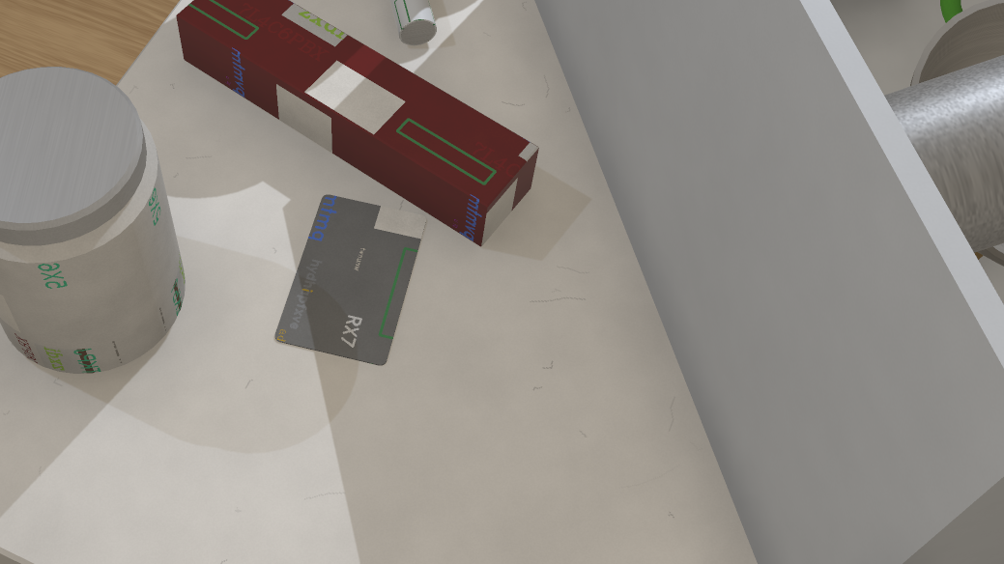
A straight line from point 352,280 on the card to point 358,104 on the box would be 8.7 cm long.
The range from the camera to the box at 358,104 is 61.1 cm.
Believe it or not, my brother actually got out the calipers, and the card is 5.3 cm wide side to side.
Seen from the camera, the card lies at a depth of 59.4 cm.
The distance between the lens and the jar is 46.7 cm.
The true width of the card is 5.3 cm.
